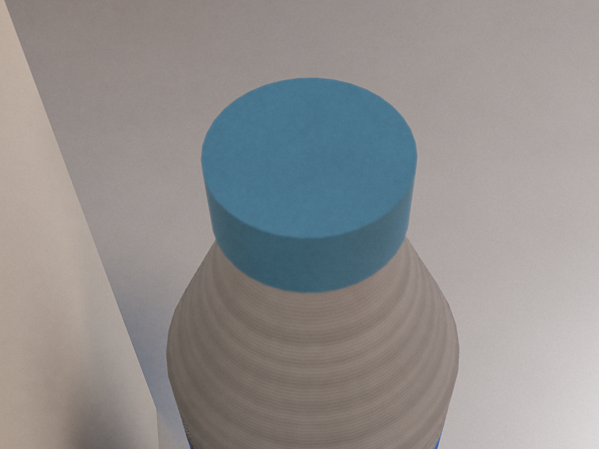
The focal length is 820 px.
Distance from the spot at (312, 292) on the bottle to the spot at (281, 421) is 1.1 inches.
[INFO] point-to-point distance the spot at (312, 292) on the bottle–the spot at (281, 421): 1.1 inches
